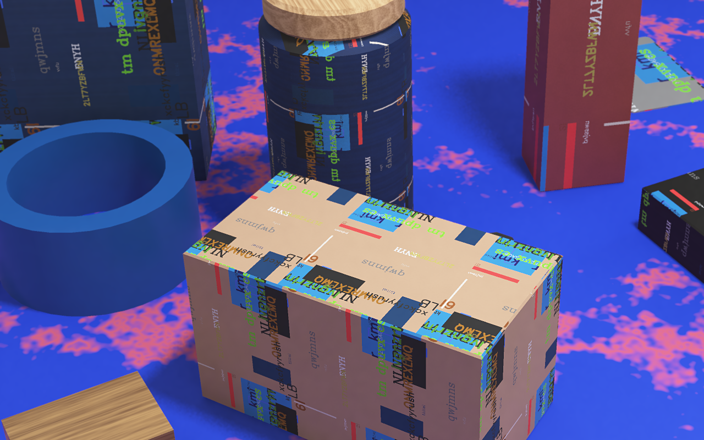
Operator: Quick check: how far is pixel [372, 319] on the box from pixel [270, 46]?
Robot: About 6.3 inches.
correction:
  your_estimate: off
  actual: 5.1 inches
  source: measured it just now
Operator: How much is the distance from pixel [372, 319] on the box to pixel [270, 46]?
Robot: 5.1 inches.
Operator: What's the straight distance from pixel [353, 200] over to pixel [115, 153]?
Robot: About 5.5 inches.
